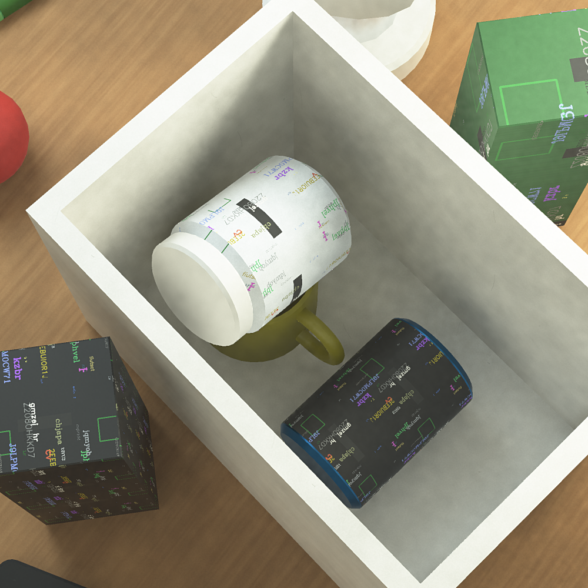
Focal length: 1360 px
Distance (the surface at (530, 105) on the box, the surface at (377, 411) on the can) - 21.1 cm
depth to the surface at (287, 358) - 93.5 cm
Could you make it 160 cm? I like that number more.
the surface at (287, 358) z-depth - 93.5 cm
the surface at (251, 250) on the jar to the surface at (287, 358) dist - 18 cm
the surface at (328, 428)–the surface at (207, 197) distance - 17.5 cm
